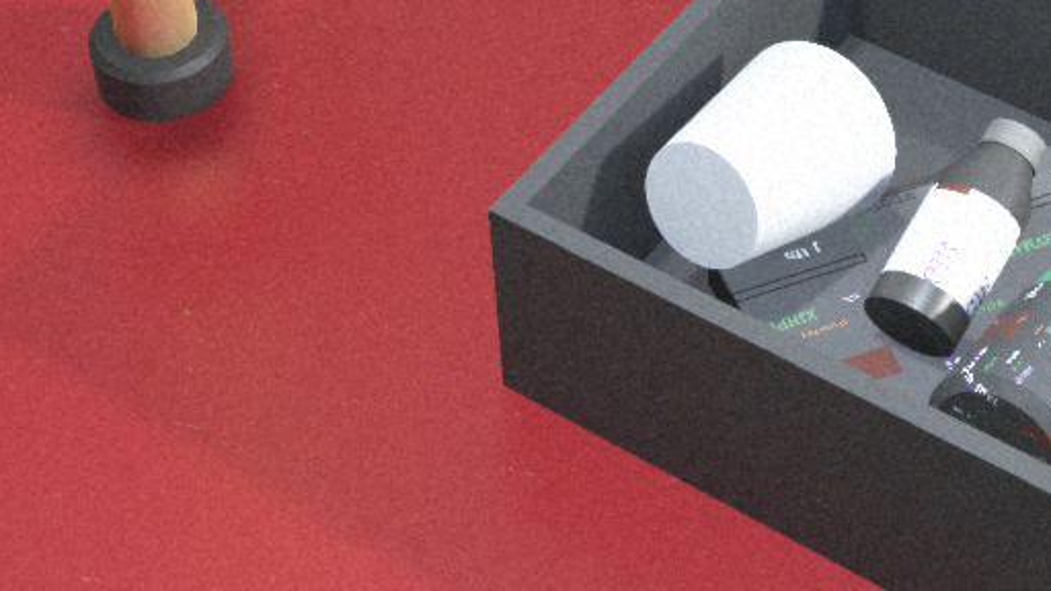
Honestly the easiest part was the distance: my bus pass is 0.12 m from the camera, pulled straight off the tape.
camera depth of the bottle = 1.29 m
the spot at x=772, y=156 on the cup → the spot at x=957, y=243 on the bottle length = 0.09 m
